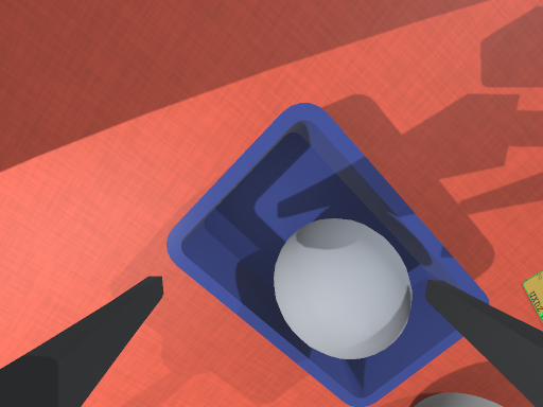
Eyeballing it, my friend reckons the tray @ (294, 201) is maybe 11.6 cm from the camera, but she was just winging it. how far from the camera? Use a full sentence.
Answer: The distance between the lens and the tray @ (294, 201) is 13.3 cm.
